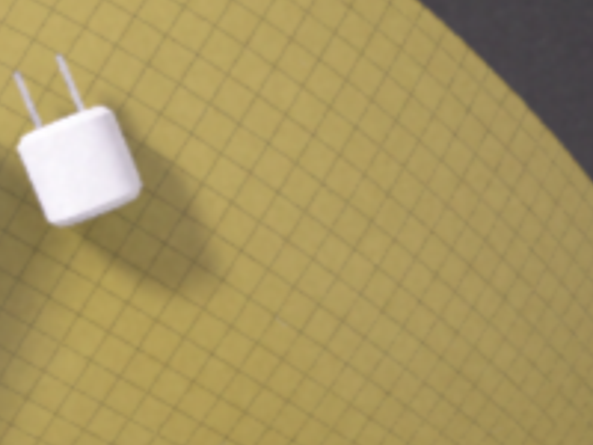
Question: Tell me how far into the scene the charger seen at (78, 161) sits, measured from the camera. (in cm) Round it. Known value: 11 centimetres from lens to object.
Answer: 11 centimetres.

